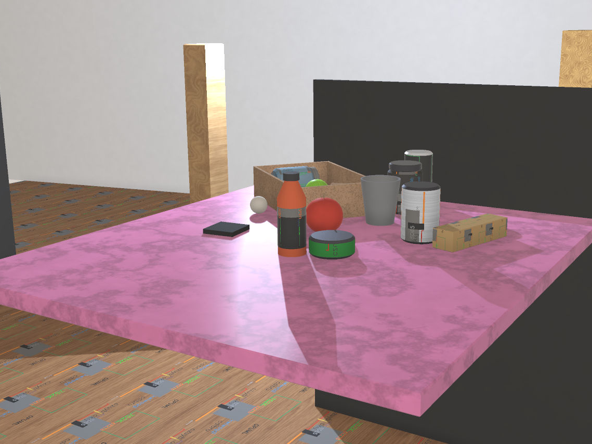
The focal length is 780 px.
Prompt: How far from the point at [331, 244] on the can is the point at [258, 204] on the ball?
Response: around 38 cm

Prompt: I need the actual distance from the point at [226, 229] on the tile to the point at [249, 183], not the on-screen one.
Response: around 408 cm

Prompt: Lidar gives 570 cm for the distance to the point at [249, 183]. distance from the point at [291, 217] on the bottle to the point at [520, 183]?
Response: around 86 cm

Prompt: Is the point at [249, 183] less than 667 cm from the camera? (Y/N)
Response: Y

